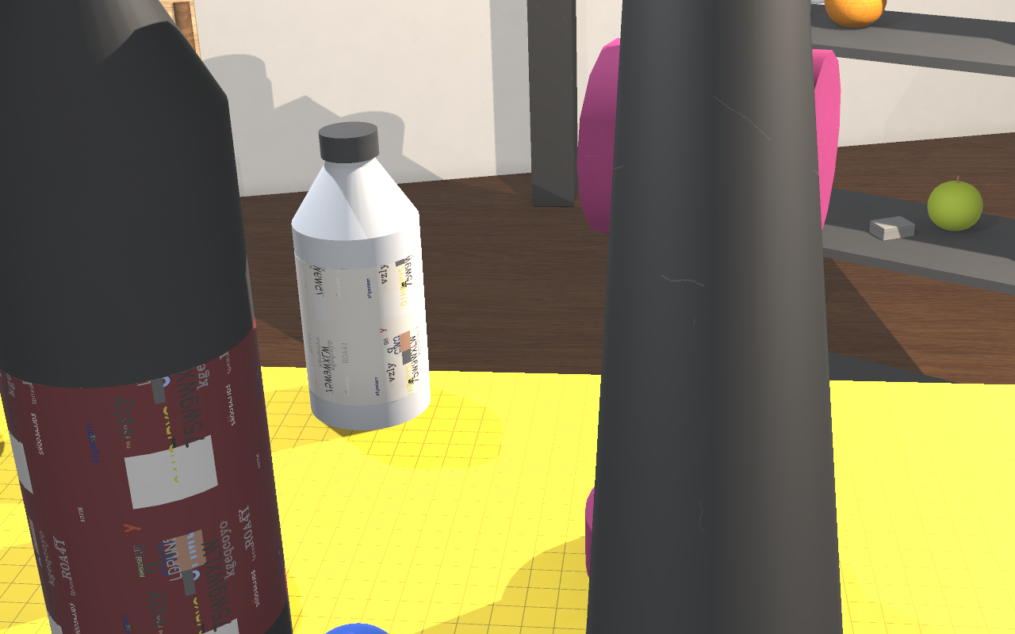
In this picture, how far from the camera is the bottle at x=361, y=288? about 67.3 centimetres
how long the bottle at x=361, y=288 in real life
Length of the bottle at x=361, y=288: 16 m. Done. I think there's been a mix-up: it looks like 16.2 centimetres, not 16 m.
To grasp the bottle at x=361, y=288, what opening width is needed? about 6.4 centimetres
